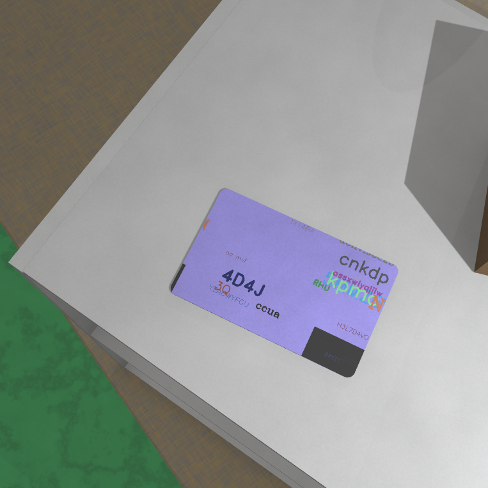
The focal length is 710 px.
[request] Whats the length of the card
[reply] It's about 86 millimeters long.
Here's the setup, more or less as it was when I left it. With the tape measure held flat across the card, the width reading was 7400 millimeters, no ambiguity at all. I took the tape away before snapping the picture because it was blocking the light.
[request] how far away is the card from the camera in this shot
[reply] It's about 309 millimeters away.
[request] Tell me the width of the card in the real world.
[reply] About 54 millimeters, going by the photo. Is 7400 millimeters a typo?
